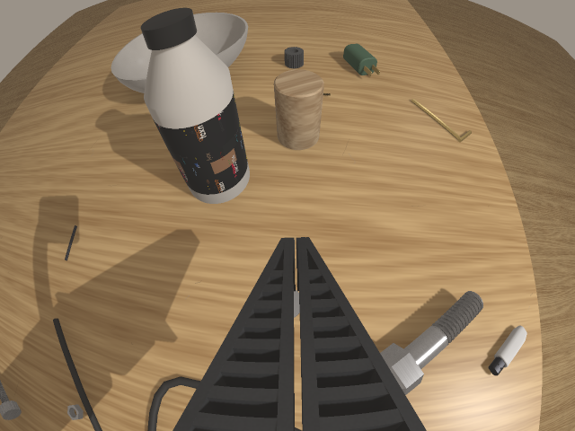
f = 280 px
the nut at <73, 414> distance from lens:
140 millimeters
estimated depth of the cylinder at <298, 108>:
214 millimeters
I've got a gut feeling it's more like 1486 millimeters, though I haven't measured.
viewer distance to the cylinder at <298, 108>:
214 millimeters
